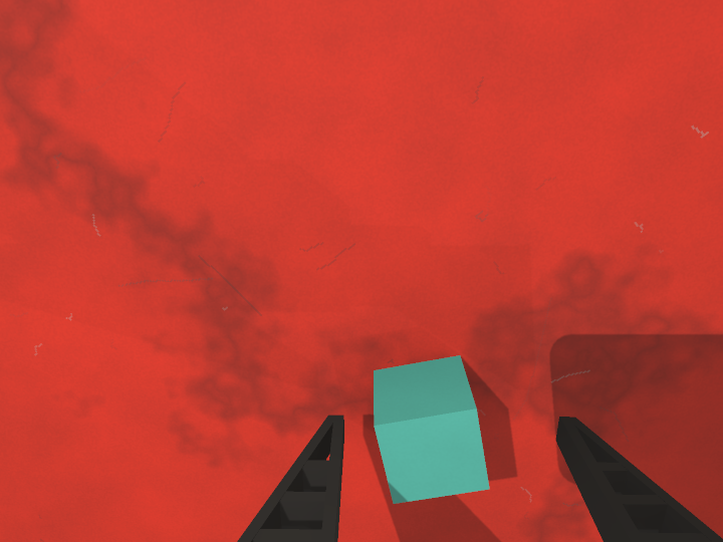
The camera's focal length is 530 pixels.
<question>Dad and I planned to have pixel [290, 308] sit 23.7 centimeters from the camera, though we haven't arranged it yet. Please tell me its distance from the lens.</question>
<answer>16.4 centimeters.</answer>
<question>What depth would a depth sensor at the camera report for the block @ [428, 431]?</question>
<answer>14.6 centimeters.</answer>
